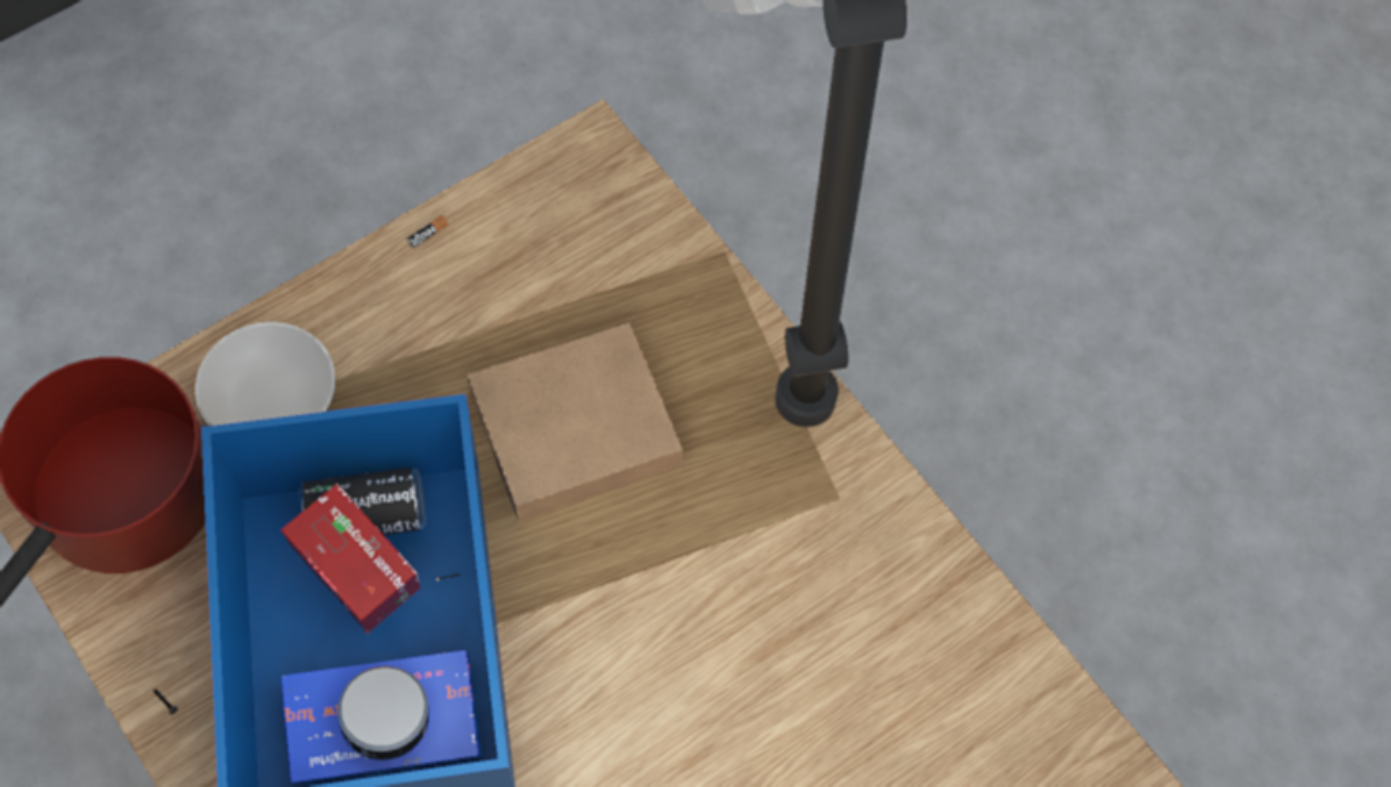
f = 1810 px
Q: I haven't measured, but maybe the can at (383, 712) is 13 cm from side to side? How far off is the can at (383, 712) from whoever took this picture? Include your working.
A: True size ≈ 8.4 cm
Endpoints: (338, 713), (428, 713)
Size in the image = 428 - 338 = 90 px
Distance from the camera = focal length × true size / size in the image = 1810 × 8.4 / 90 = 168.9 cm
